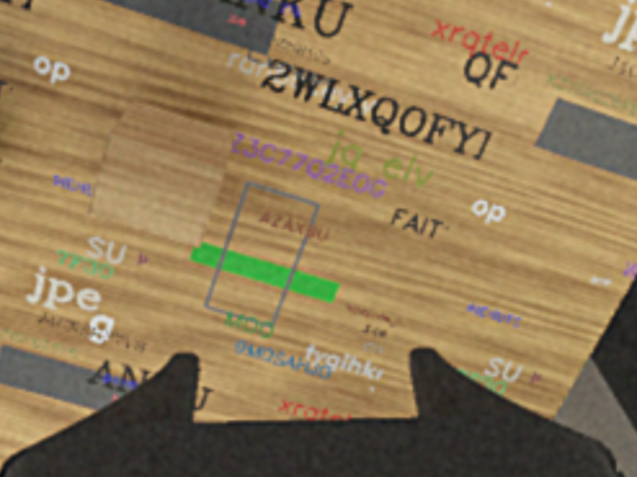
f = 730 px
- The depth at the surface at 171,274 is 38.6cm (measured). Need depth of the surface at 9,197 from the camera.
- 36.5cm.
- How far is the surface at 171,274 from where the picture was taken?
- 38.6cm.
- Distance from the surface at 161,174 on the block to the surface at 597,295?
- 23.8cm.
